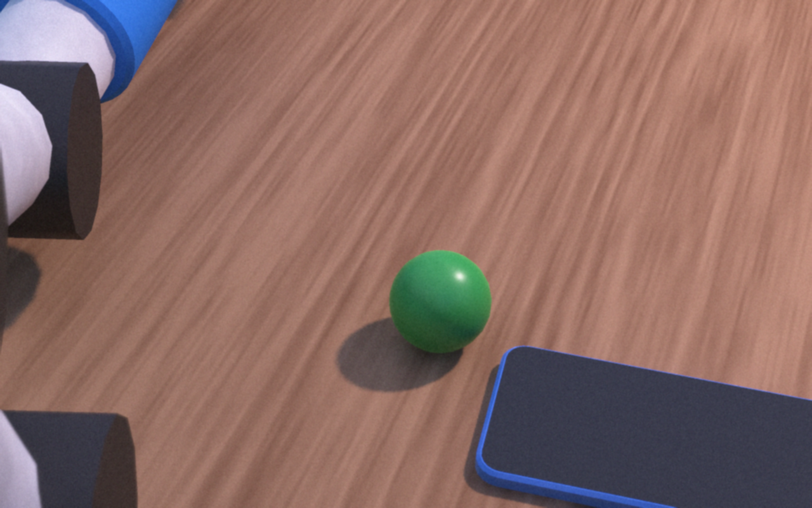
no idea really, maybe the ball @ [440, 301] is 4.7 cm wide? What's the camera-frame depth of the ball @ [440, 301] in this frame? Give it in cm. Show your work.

Real size ≈ 4.2 cm
Edges: (389, 301), (491, 301)
Size in pixels = 491 − 389 = 102 px
Focal length ≈ 1430 px
Depth = focal length × real size ÷ size in pixels = 1430 × 4.2 ÷ 102 = 58.9 cm
